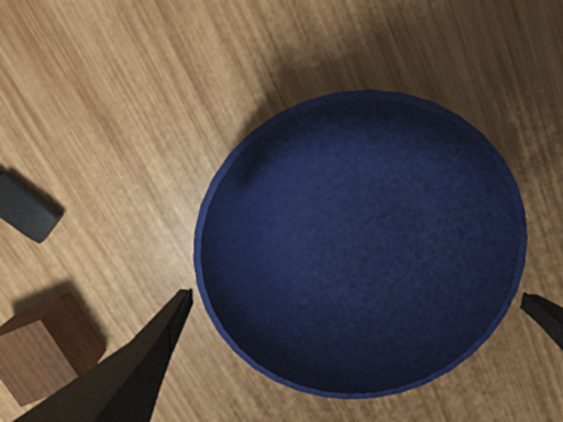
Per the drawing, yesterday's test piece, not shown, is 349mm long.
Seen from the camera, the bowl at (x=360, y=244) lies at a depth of 191mm.
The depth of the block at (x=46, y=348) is 184mm.
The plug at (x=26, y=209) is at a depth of 186mm.
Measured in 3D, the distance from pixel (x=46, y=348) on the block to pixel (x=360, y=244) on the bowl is 152mm.
